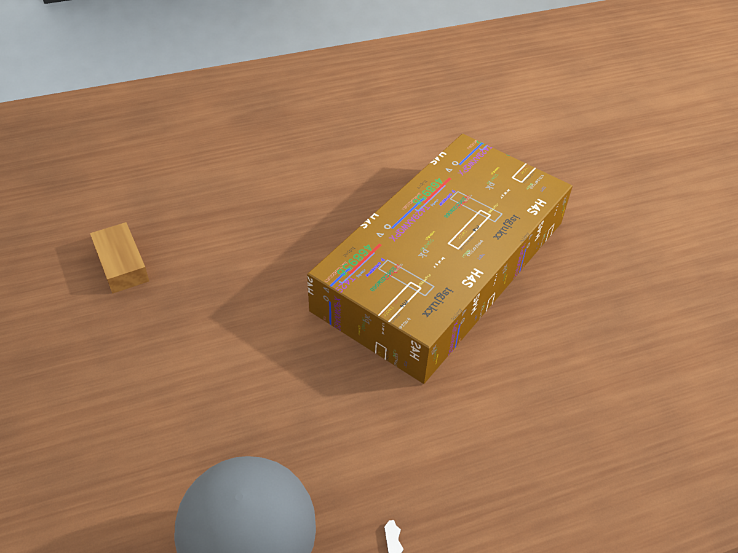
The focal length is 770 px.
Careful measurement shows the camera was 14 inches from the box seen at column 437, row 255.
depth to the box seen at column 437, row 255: 14 inches.
